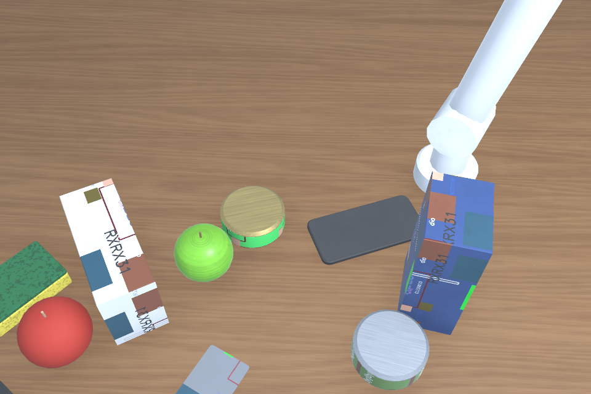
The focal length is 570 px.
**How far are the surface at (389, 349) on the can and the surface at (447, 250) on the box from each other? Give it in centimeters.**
14.4

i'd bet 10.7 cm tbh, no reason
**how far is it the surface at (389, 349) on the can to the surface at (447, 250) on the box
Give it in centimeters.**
14.4

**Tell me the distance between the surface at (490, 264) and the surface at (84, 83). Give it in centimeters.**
70.3

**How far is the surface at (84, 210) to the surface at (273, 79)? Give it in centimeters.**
42.7

